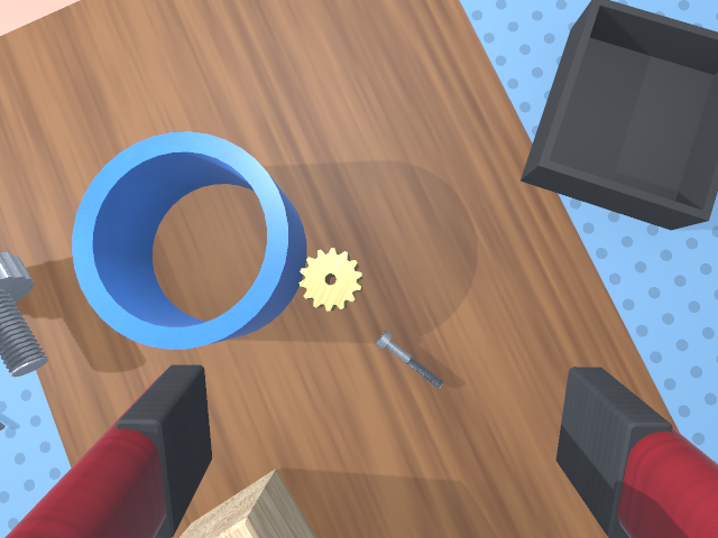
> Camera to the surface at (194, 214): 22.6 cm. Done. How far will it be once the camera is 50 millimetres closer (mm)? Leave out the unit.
176
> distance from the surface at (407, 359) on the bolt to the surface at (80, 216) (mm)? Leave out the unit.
163
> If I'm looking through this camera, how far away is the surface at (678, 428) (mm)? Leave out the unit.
207
